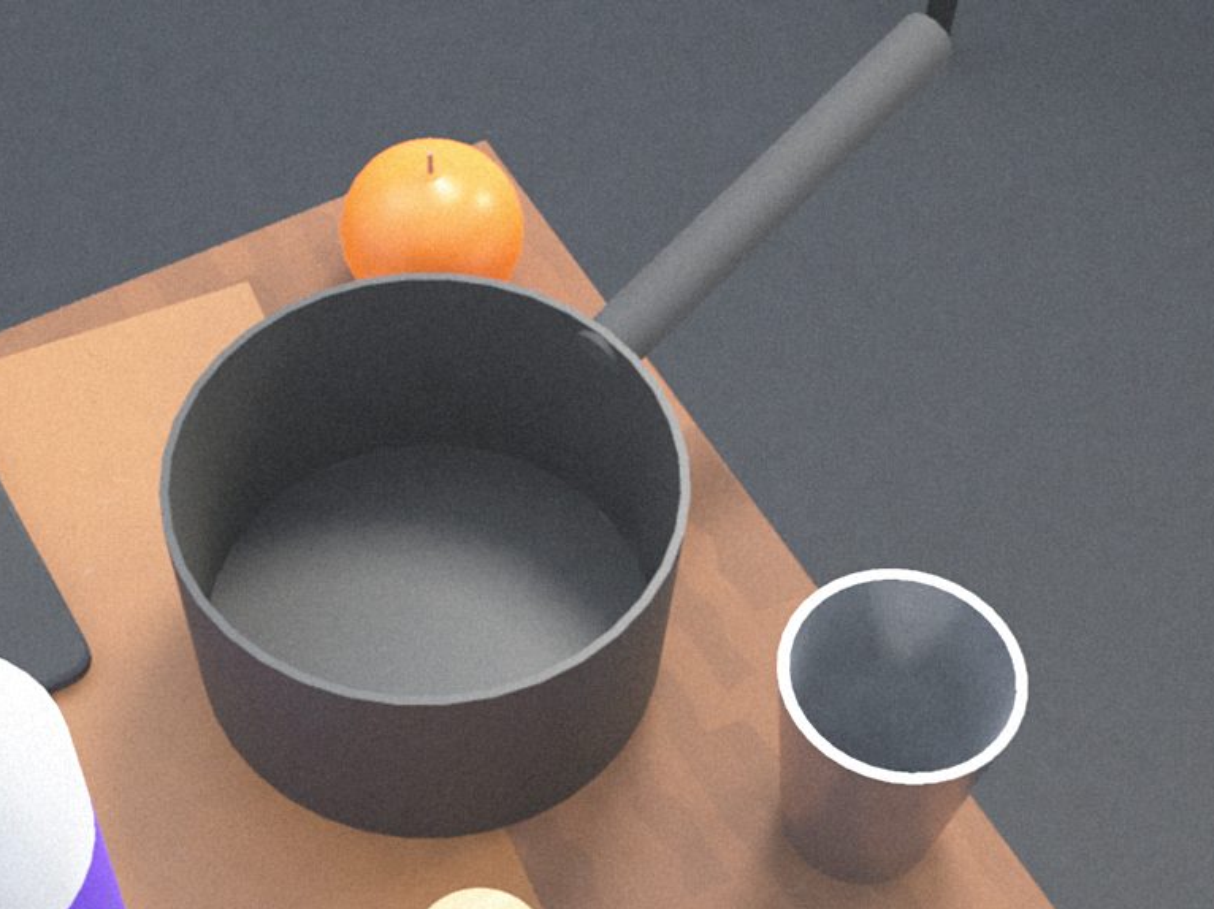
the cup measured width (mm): 70
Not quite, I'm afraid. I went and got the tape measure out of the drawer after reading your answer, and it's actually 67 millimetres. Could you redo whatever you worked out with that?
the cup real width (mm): 67
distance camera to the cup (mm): 706
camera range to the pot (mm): 774
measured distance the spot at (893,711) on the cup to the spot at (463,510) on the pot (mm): 167
